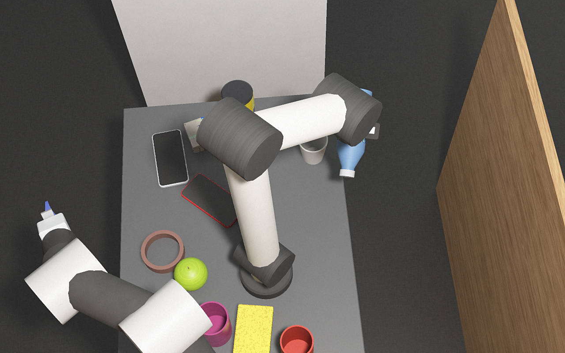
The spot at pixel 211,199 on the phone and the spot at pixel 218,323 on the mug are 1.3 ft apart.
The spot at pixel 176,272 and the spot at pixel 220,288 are 0.5 ft apart.
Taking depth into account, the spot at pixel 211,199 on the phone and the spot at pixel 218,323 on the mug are 1.3 ft apart.
